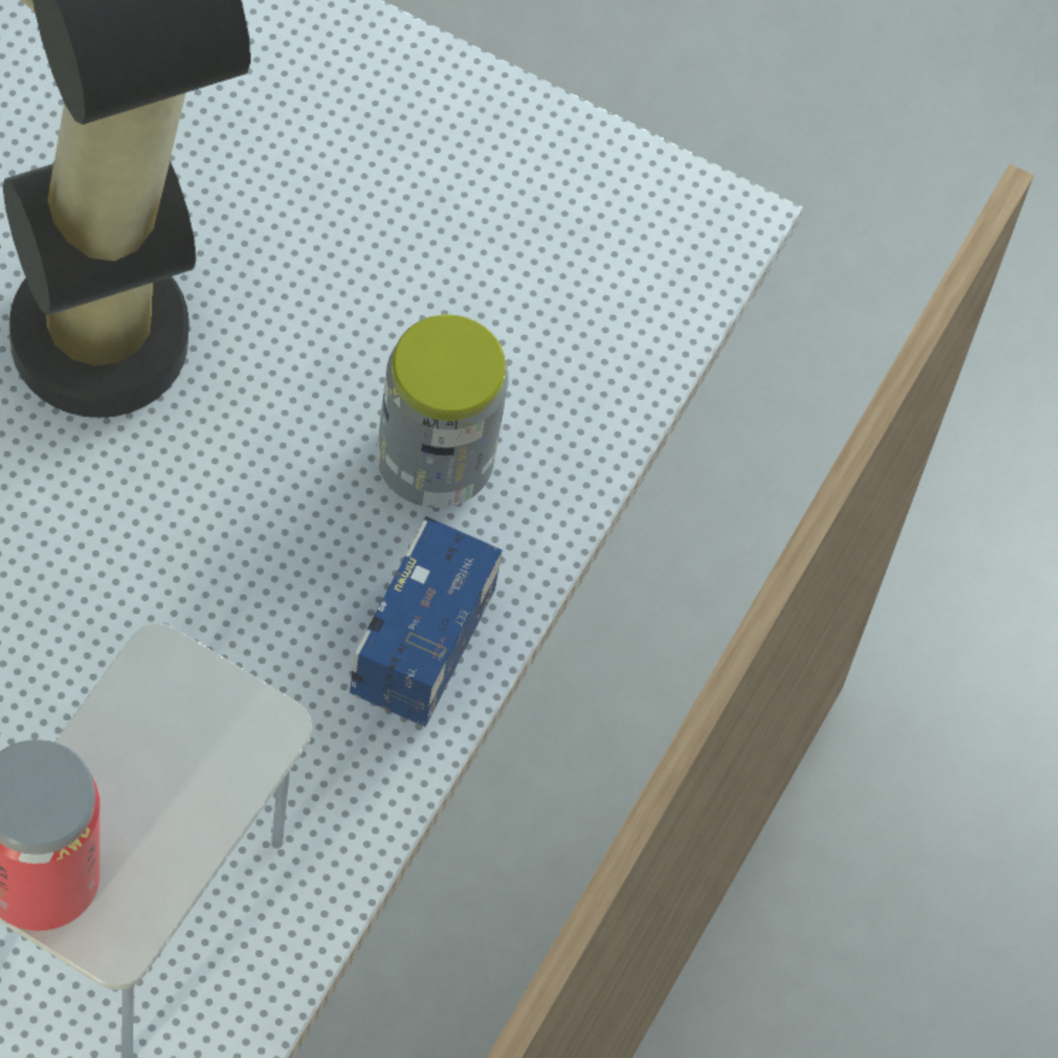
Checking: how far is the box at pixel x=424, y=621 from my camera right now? ~3.15 metres.
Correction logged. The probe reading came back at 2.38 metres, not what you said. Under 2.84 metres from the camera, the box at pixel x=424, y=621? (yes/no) Yes.
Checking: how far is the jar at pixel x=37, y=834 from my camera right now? ~2.1 metres.
